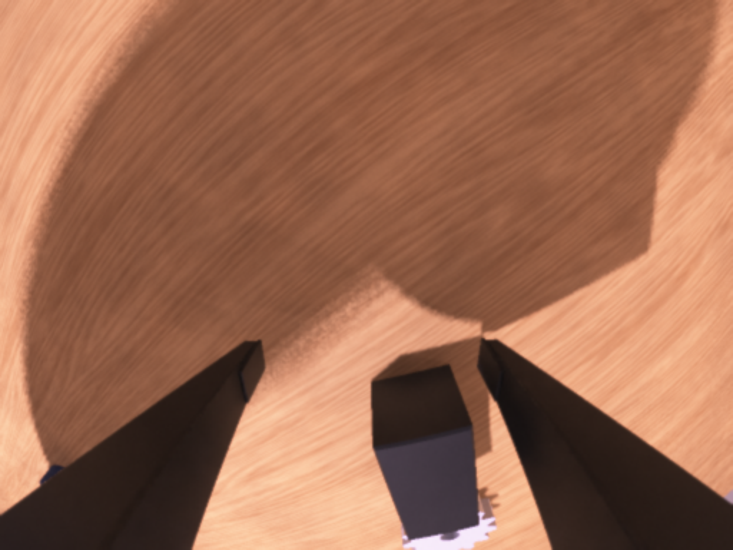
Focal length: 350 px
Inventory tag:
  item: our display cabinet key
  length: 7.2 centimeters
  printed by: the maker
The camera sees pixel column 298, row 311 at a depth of 11.7 centimeters.
